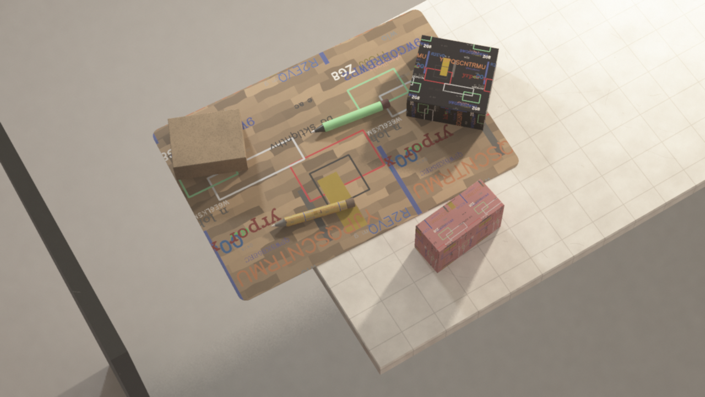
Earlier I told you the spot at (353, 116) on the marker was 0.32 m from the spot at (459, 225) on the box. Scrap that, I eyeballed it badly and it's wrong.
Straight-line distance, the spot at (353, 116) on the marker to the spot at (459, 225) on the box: 0.28 m.
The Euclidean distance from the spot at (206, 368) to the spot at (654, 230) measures 0.99 m.
